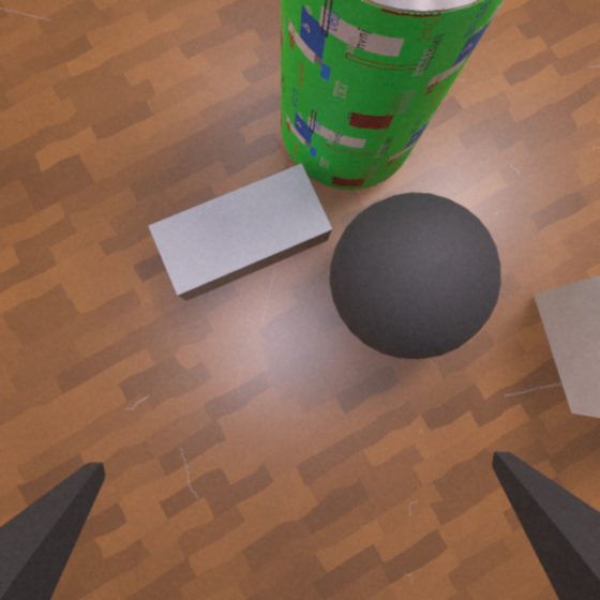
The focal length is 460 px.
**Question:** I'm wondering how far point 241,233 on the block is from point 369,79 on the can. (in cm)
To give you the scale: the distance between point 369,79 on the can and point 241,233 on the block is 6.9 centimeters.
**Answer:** 6.9 centimeters.

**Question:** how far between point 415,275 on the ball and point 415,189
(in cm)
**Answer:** 7.1 centimeters.

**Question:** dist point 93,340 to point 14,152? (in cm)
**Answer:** 7.9 centimeters.

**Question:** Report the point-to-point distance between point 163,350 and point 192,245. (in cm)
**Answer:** 4 centimeters.

